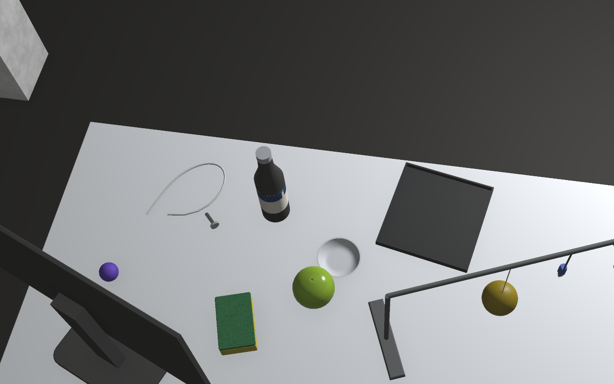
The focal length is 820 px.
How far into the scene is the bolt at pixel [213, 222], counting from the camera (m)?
About 1.74 m.
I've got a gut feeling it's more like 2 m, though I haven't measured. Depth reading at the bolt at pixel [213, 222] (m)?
1.74 m from the camera.
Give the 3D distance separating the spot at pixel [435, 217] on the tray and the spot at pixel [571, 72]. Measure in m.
That's roughly 1.51 m.
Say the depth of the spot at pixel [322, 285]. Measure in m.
Close to 1.59 m.
